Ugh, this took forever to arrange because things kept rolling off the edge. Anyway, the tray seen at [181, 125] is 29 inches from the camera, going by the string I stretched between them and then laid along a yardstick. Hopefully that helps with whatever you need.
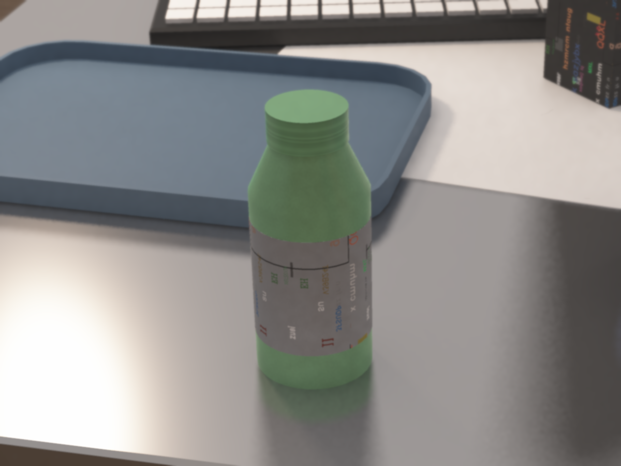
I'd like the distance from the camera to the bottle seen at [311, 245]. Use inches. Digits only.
19.6
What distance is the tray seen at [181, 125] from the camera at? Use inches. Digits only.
29
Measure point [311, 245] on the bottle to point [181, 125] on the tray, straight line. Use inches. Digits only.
10.1
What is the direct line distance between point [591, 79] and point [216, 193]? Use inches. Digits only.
8.7
